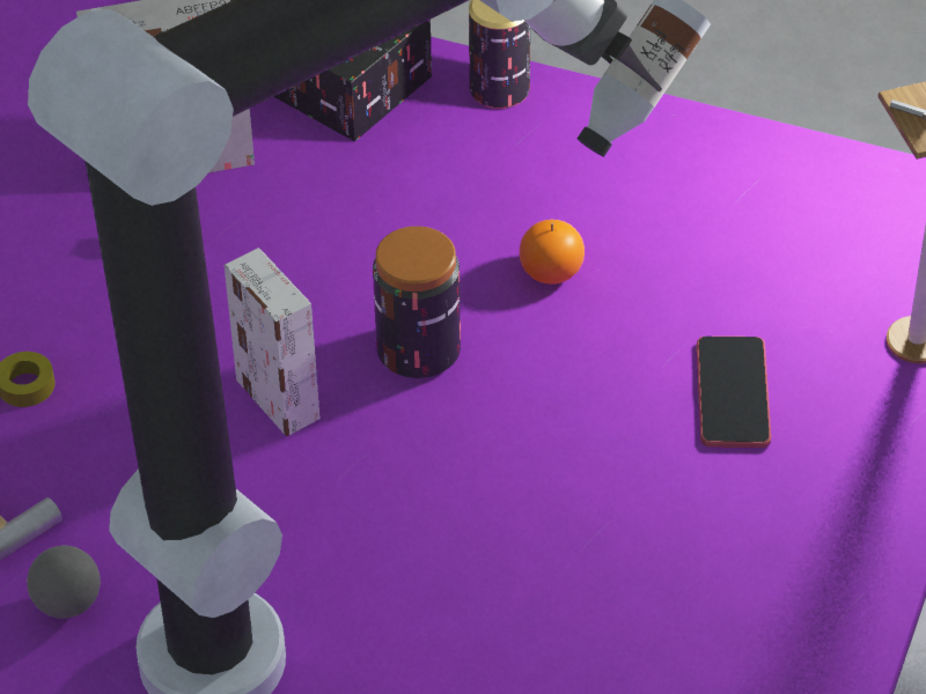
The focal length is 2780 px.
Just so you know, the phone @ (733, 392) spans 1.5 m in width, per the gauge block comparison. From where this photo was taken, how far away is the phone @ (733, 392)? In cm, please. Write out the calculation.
1.5 m can't be right, so I'll go by the picture.
Actual size ≈ 6.8 cm
Opposite edges: (698, 393), (767, 390)
Size in the image = √((767 − 698)² + (393 − 390)²) = 69 px
Depth = focal length × actual size ÷ size in the image = 2780 × 6.8 ÷ 69 = 274.0 cm
